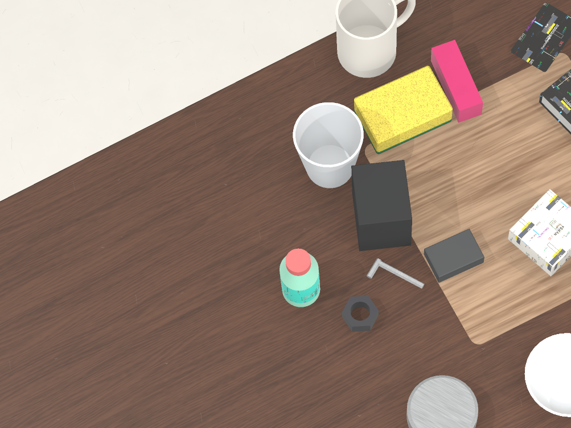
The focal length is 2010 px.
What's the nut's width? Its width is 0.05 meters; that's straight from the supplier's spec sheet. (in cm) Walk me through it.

True size = 5.0 cm (given)
So the width is 5.0 cm.
